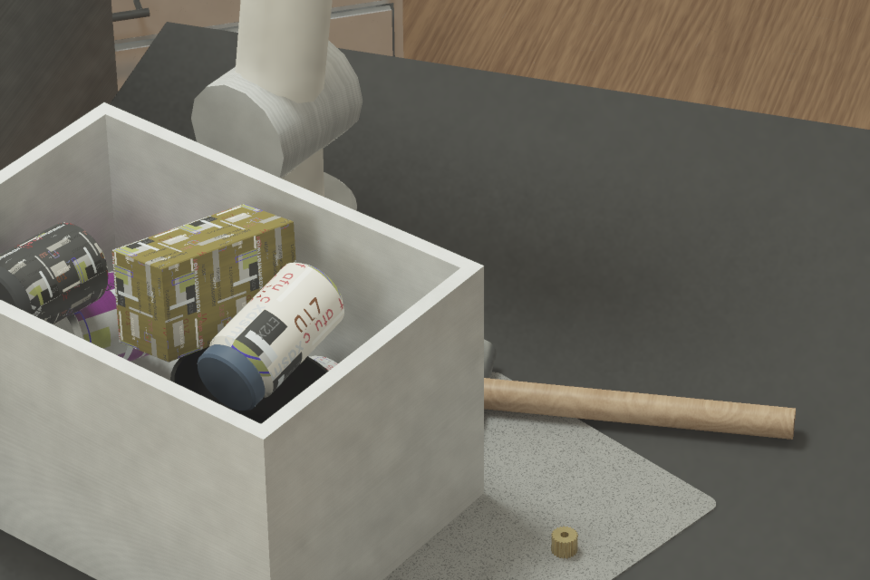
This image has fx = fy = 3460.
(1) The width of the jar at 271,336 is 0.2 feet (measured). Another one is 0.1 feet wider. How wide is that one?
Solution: That would be 0.3 feet.
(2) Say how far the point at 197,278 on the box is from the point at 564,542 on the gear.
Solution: It comes to 1.2 feet.
